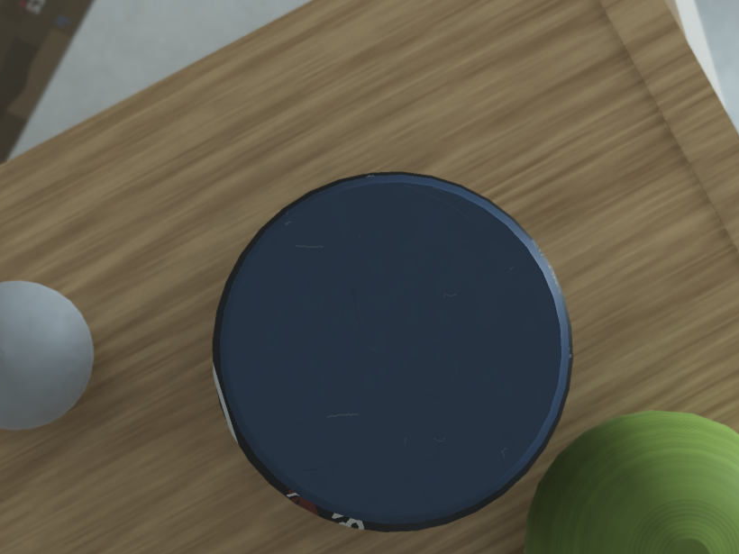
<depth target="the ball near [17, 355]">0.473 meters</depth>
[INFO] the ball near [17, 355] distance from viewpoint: 0.473 meters
